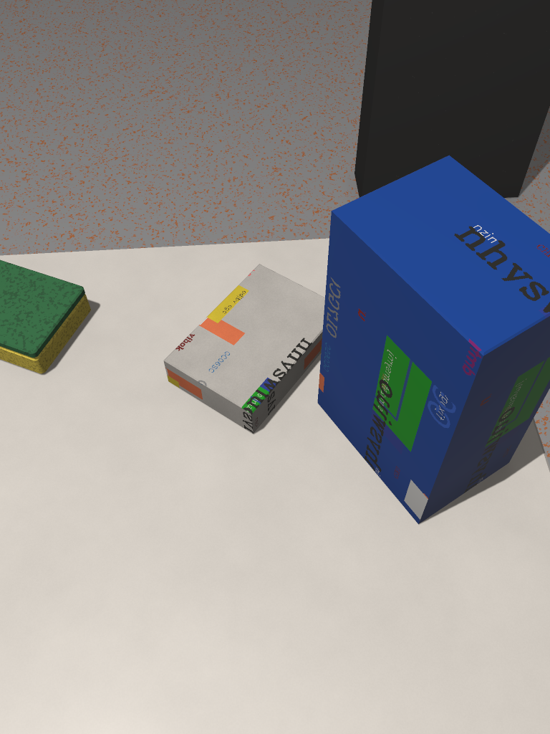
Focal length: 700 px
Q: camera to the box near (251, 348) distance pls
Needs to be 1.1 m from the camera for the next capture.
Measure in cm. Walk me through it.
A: Actual span ≈ 7.0 cm
Edge pixels: (212, 311), (296, 381)
Span in the image = √((296 - 212)² + (381 - 311)²) = 109 px
Distance from the camera = focal length · actual span / span in the image = 700 · 7.0 / 109 = 45.0 cm
